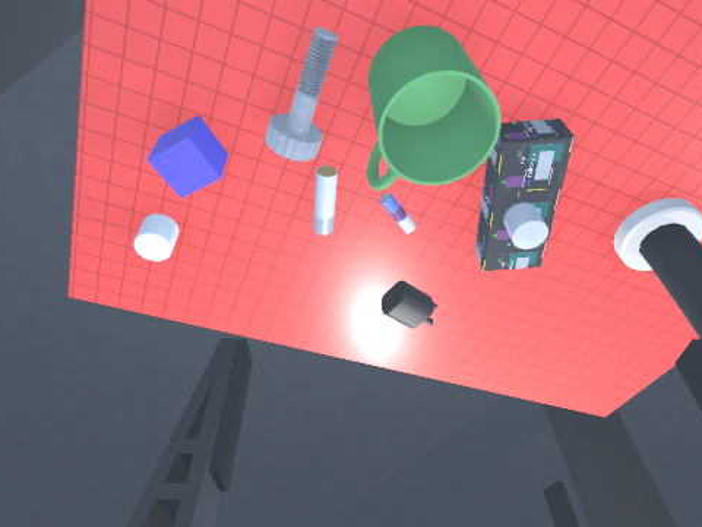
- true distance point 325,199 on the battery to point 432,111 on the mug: 12.9cm
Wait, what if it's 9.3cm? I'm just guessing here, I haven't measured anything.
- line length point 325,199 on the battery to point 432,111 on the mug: 12.9cm
